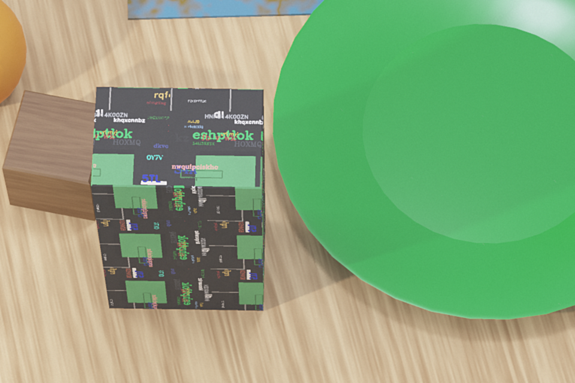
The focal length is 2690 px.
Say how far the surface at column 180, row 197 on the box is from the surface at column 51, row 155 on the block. 0.5 feet
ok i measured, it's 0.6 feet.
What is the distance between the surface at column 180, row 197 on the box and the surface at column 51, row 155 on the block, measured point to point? 0.6 feet
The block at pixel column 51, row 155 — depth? 6.3 feet
